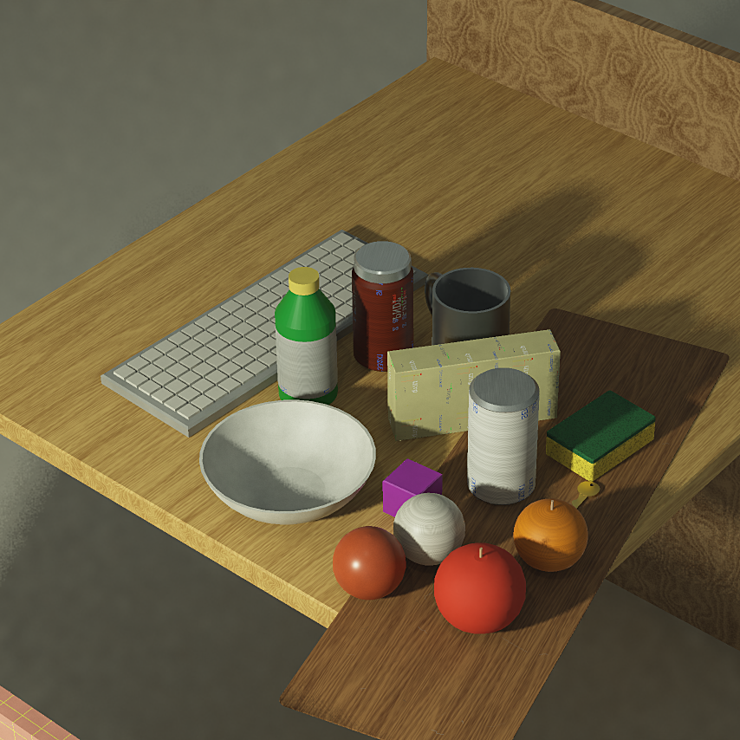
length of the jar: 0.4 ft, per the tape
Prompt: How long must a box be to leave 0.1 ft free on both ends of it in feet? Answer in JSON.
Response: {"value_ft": 0.6}

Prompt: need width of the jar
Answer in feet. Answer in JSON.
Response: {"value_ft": 0.2}

